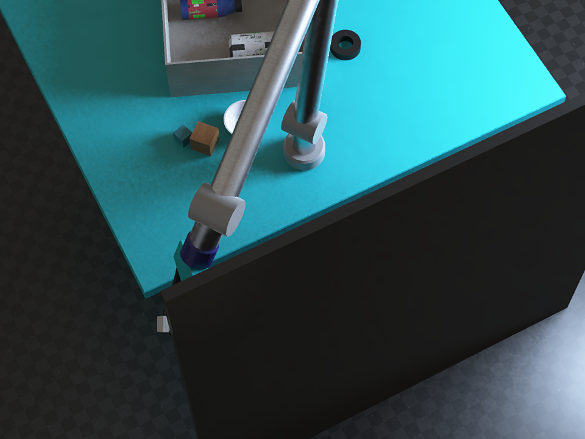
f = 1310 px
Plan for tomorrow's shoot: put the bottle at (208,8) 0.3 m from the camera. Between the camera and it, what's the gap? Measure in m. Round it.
2.7 m
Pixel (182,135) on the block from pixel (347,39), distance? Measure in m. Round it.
0.4 m
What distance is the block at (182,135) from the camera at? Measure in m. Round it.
2.6 m
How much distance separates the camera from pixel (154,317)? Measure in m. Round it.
3.2 m
